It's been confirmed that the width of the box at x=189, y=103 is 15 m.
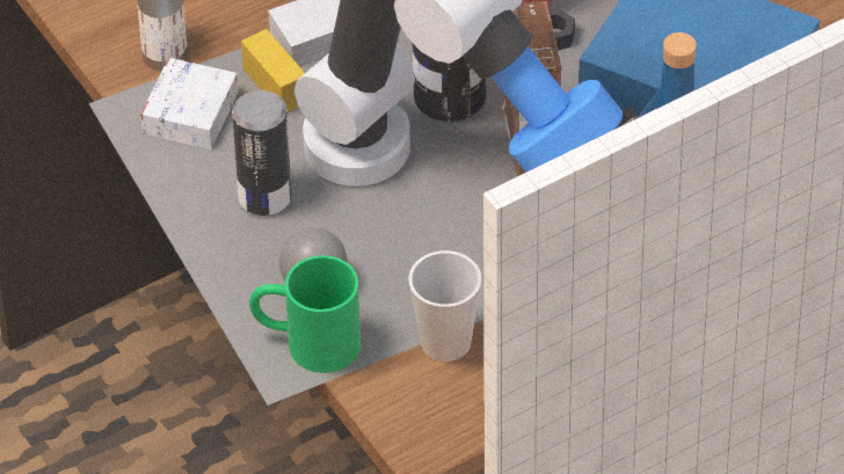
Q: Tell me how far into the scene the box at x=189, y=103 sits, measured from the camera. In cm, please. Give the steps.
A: 15 m can't be right, so I'll go by the picture.
True size ≈ 8.1 cm
Opposite edges: (151, 94), (228, 112)
Apparent size = sqrt((228 - 151)^2 + (112 - 94)^2) = 79 px
Focal length ≈ 3860 px
Distance = focal length * true size / apparent size = 3860 * 8.1 / 79 = 395.8 cm
